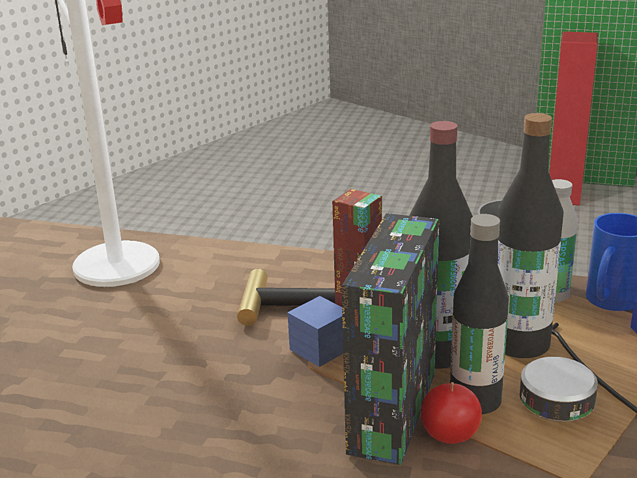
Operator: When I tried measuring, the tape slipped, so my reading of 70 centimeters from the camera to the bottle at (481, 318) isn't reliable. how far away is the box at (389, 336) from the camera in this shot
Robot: 87.8 centimeters
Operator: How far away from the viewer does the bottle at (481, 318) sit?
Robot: 96 centimeters
